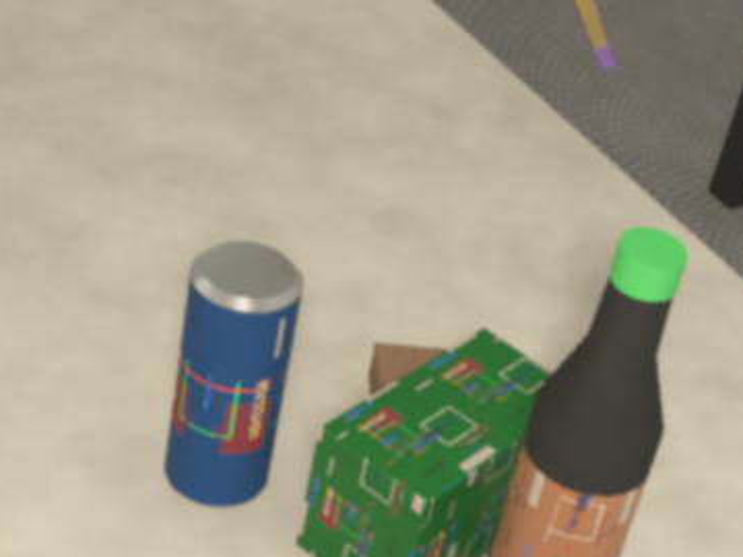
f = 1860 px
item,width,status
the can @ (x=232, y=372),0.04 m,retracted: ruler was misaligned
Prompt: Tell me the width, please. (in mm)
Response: 51mm

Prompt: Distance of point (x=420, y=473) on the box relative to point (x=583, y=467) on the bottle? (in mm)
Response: 89mm

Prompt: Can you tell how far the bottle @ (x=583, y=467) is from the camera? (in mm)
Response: 816mm

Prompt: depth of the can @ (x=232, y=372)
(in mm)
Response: 873mm

